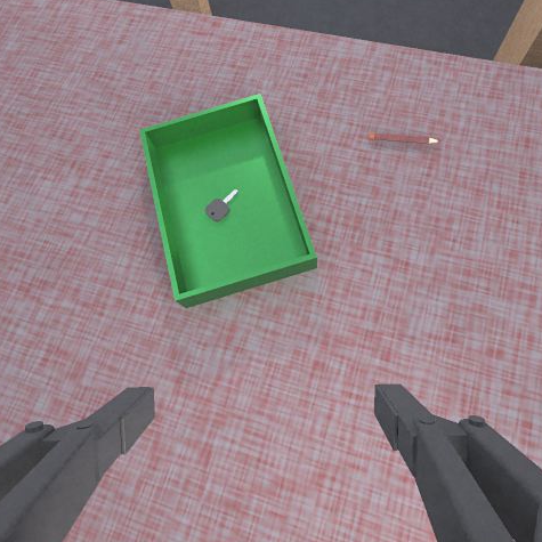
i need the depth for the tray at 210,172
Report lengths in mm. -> about 472 millimetres
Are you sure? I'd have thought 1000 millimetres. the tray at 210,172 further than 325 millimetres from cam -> yes
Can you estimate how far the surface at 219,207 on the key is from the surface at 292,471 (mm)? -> about 303 millimetres
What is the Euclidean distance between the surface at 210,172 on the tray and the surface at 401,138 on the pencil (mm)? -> about 241 millimetres
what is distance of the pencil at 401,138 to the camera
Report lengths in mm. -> about 450 millimetres
